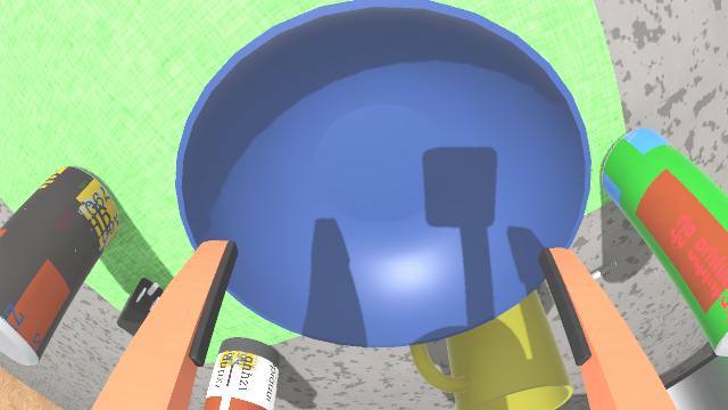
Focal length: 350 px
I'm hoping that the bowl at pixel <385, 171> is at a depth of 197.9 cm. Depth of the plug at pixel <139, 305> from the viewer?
23 cm

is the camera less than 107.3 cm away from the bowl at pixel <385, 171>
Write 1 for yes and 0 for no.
1

